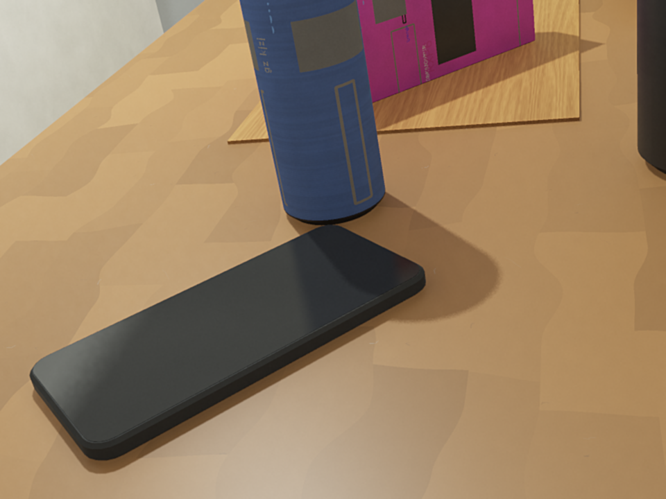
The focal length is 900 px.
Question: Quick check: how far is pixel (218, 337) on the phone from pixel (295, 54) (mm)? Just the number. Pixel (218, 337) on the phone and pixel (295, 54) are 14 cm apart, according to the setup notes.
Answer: 140

